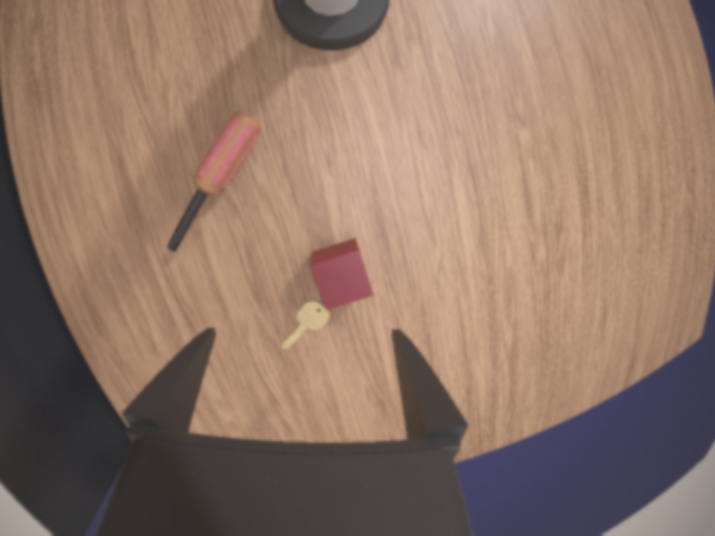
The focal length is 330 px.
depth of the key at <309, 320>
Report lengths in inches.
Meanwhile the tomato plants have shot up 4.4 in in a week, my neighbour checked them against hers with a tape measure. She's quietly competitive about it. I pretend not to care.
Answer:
11.4
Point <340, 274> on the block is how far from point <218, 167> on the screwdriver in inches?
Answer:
4.7
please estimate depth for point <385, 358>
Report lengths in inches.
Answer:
12.3
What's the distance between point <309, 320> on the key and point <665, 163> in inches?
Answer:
17.9
